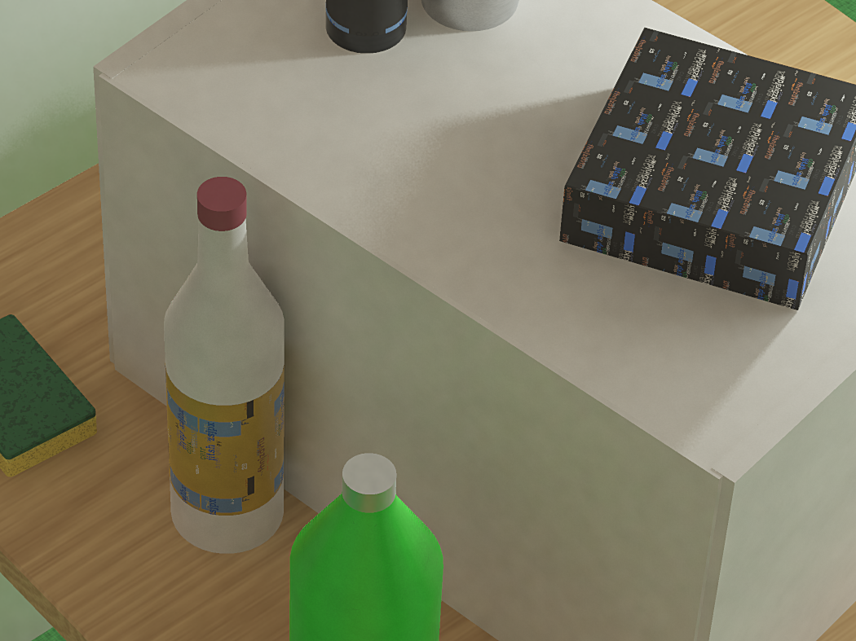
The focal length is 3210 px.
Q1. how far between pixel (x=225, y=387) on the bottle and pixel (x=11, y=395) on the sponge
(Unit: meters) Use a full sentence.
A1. Between pixel (x=225, y=387) on the bottle and pixel (x=11, y=395) on the sponge, the distance is 0.24 meters.

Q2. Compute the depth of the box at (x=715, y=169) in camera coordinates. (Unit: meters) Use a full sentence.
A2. The range from the camera to the box at (x=715, y=169) is 1.91 meters.

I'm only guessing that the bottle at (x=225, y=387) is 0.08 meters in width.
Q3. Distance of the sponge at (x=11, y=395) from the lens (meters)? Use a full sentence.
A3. The camera sees the sponge at (x=11, y=395) at a depth of 2.2 meters.

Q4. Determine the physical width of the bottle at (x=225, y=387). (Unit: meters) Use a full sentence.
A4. The true width of the bottle at (x=225, y=387) is 0.07 meters.

